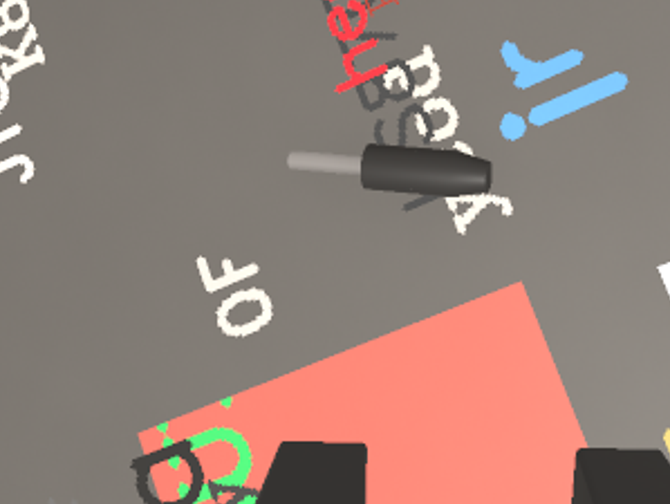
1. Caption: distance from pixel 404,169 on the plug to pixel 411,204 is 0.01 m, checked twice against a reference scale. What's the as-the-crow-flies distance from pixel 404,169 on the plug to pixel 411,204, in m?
0.01
